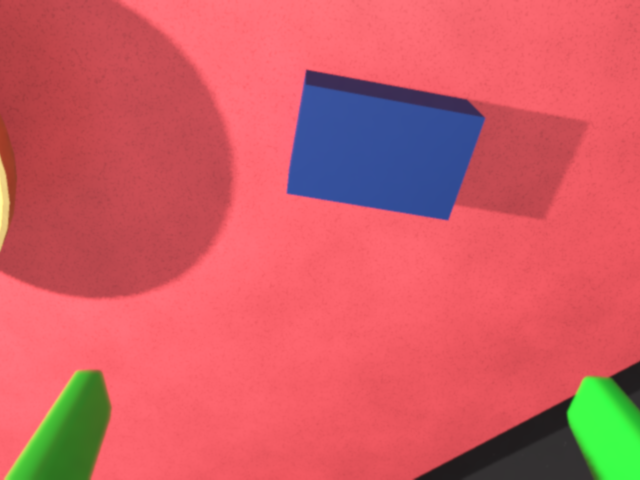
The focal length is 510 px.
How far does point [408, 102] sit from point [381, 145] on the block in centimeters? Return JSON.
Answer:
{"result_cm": 2.3}
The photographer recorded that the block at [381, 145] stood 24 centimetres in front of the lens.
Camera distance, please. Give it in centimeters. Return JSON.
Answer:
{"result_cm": 24}
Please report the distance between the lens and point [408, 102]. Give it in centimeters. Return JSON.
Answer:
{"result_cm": 23.2}
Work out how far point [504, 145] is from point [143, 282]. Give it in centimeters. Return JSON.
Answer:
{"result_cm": 22.7}
